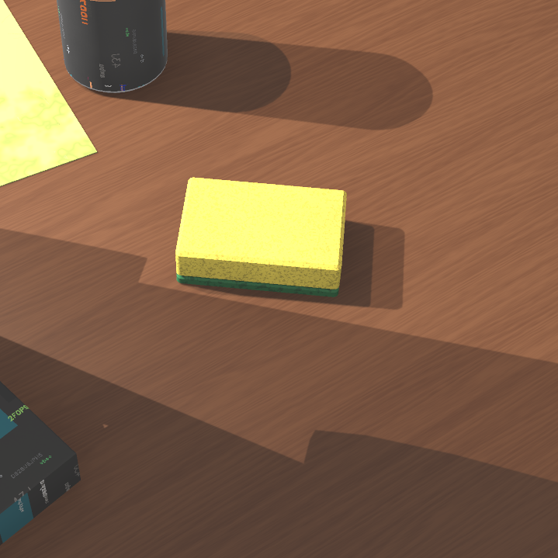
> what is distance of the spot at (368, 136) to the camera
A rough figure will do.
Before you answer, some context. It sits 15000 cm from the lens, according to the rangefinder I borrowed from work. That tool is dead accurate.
That 15000 cm doesn't fit this picture. I'd estimate 78 cm.
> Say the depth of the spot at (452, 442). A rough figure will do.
65 cm or so.
